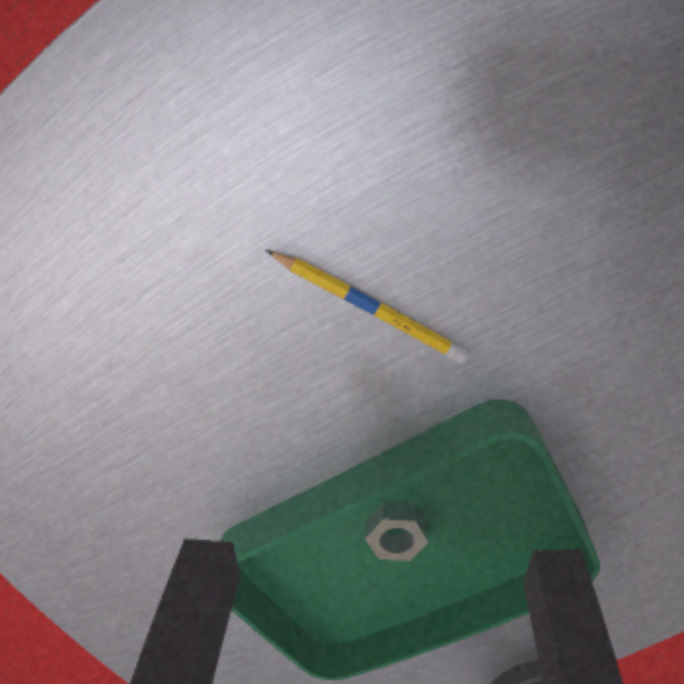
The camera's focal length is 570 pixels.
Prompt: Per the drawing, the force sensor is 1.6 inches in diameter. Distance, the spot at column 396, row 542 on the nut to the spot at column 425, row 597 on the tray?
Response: 2.5 inches.

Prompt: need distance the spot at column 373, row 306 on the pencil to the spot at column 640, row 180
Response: 5.7 inches.

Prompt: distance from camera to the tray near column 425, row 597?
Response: 13.9 inches.

